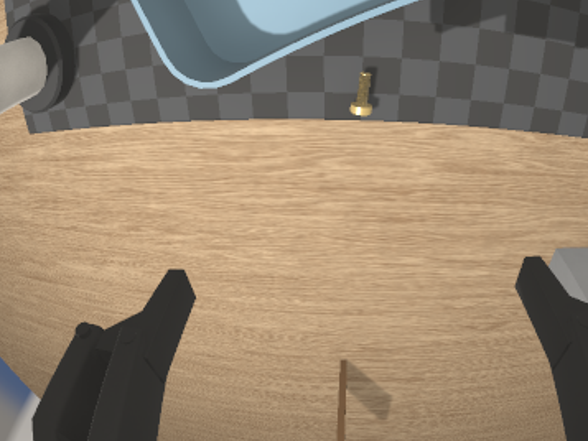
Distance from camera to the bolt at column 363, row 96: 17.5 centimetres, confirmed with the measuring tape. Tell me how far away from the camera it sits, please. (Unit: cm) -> 17.5
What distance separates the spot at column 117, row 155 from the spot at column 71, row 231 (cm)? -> 49.1
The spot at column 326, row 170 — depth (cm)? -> 97.6
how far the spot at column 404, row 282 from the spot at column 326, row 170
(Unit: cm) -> 48.8
